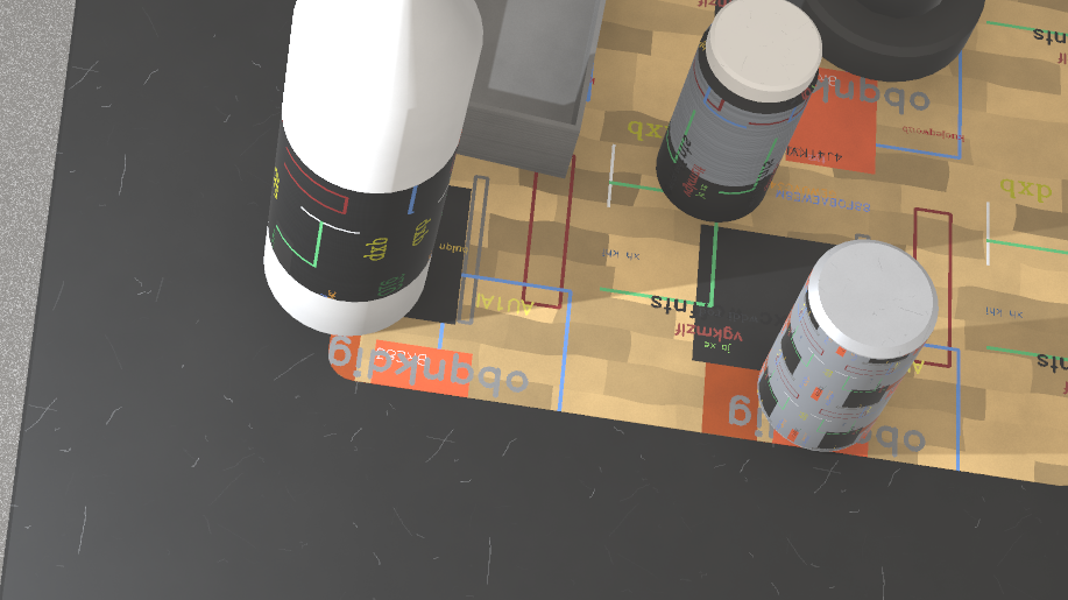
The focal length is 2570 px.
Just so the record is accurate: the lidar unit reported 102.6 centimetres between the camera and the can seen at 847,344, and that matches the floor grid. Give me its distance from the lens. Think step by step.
Depth = 102.6 cm (as stated)
Answer: 102.6 cm
